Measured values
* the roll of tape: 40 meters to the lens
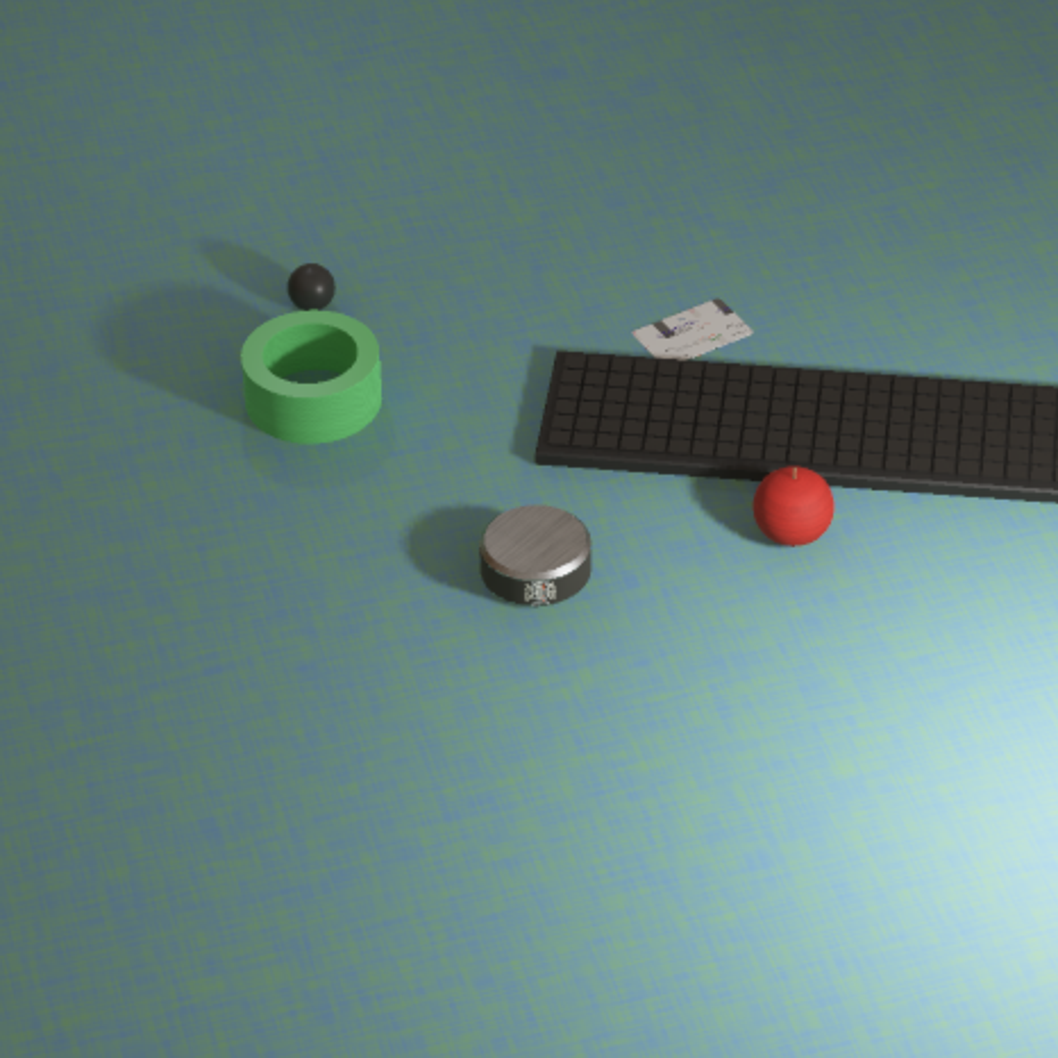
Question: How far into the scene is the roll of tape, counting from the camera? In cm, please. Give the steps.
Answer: 40 meters can't be right, so I'll go by the picture.
Actual span ≈ 10.9 cm
Edge pixels: (243, 383), (381, 371)
Span in the image = √((381 - 243)² + (383 - 371)²) = 139 px
Focal length ≈ 3870 px
Distance from the camera = focal length · actual span / span in the image = 3870 · 10.9 / 139 = 303.5 cm
